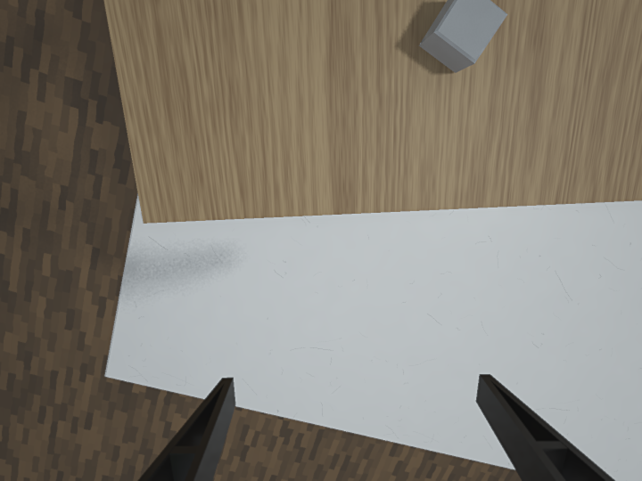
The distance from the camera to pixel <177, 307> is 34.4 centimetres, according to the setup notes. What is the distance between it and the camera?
34.4 centimetres.
